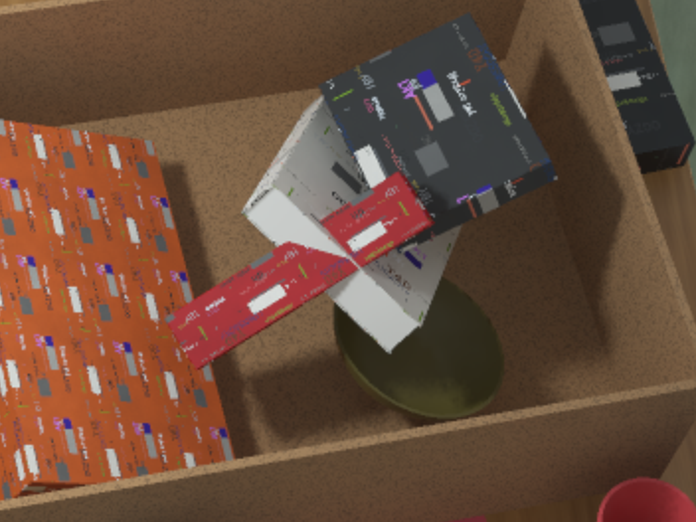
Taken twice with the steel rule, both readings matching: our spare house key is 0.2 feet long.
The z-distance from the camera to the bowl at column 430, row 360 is 6.1 feet.
